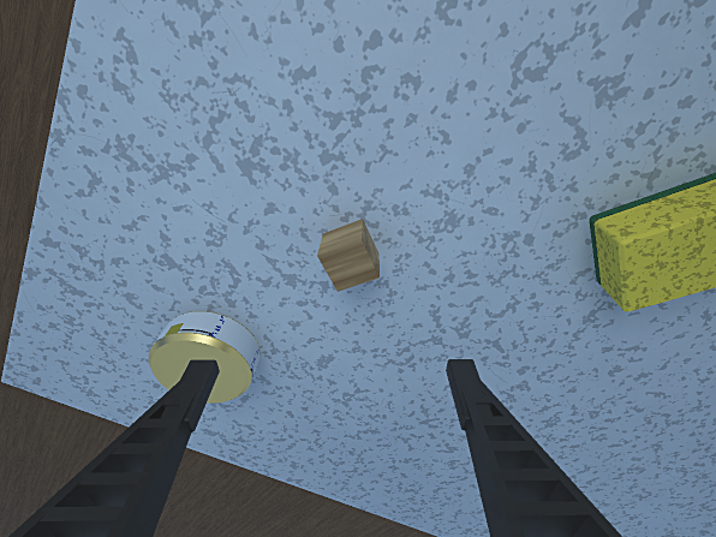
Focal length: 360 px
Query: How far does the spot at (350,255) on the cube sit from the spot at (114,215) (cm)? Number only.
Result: 17.5
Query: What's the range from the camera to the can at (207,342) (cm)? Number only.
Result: 28
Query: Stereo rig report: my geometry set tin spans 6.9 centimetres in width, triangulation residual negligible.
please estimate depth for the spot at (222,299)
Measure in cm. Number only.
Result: 30
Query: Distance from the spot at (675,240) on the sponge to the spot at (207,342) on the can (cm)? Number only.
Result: 32.5
